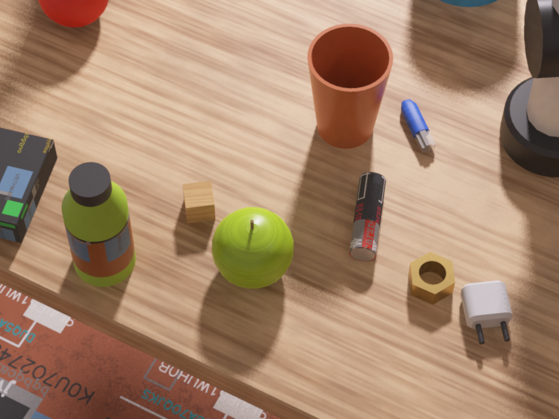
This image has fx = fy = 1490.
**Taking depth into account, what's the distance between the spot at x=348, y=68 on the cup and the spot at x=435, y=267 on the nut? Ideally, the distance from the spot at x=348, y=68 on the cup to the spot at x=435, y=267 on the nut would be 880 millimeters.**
179 millimeters

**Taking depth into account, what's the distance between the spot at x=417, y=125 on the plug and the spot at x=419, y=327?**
178 millimeters

